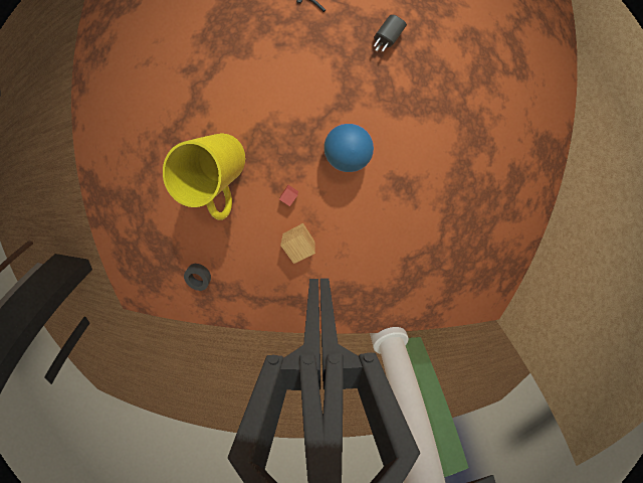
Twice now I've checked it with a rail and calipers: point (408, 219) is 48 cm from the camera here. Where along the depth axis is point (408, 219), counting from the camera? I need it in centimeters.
48 cm
